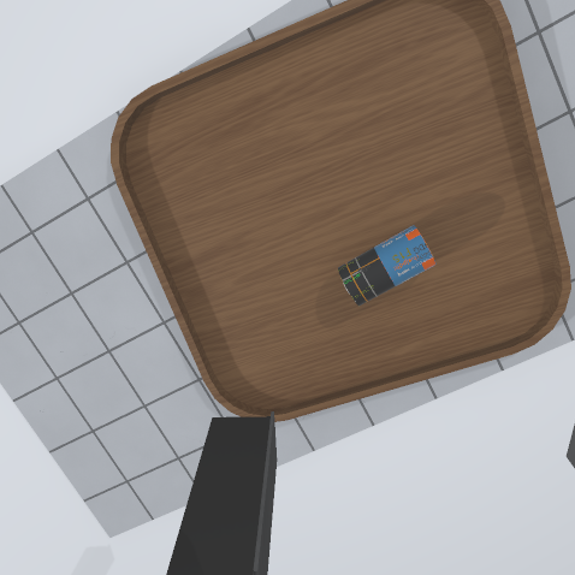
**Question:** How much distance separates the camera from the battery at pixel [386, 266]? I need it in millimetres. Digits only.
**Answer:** 254

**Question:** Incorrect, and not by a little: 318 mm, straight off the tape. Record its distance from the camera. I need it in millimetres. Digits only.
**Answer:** 318

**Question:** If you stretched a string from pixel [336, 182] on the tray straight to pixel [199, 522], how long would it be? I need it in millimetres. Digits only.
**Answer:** 278

